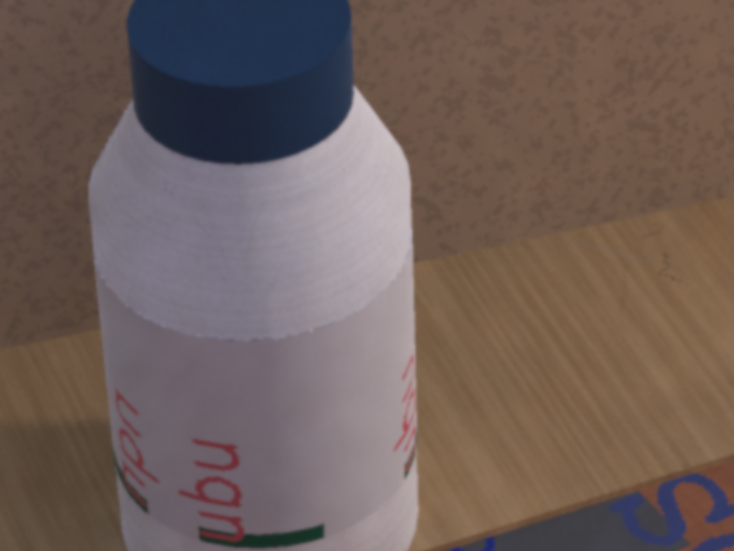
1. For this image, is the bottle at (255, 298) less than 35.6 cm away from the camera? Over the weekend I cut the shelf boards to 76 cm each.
no
